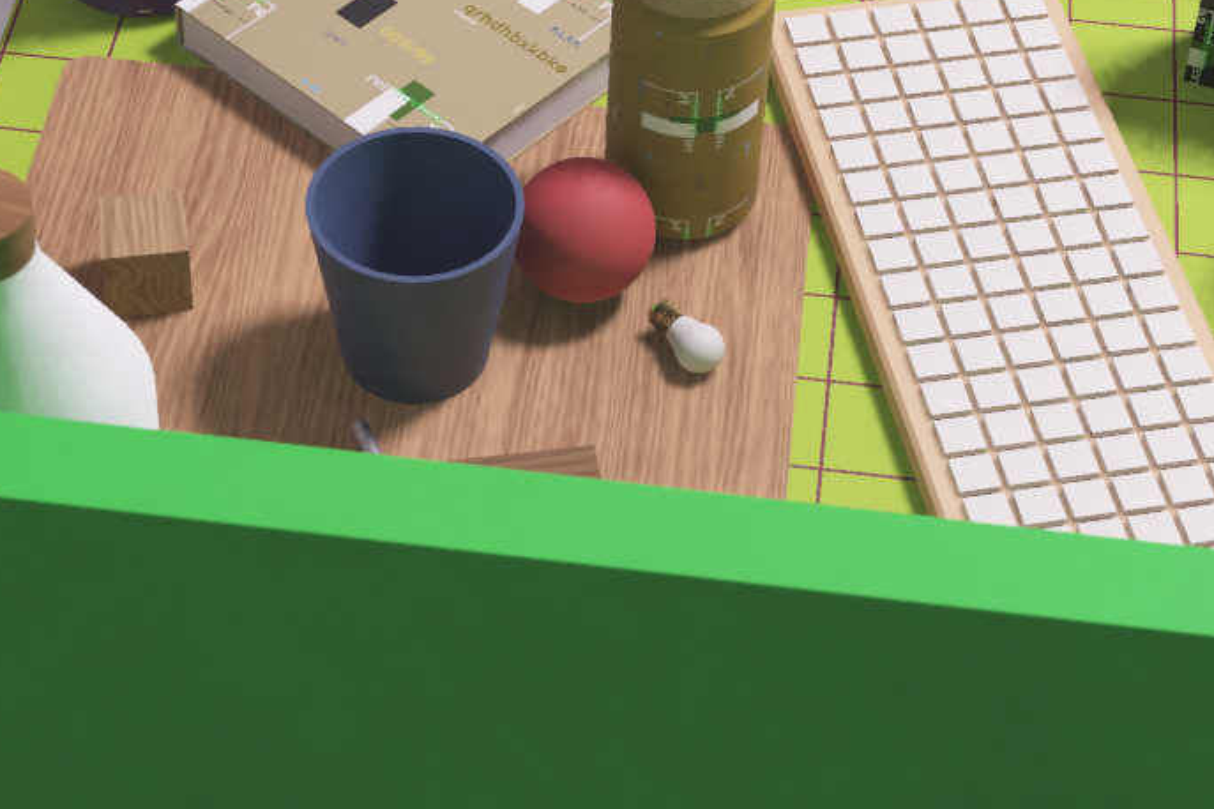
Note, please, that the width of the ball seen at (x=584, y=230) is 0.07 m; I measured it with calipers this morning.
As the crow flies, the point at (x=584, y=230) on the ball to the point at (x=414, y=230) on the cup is 0.09 m.
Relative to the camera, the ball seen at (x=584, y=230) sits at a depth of 1.75 m.
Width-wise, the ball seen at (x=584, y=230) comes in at 0.07 m.
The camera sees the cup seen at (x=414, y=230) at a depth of 1.78 m.
